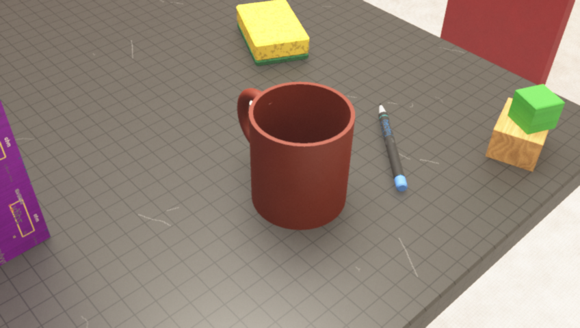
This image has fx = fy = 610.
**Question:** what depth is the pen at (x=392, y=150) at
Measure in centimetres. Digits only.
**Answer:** 52

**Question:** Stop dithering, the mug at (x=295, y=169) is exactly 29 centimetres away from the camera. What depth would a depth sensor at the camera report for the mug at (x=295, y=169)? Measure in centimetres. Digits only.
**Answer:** 29

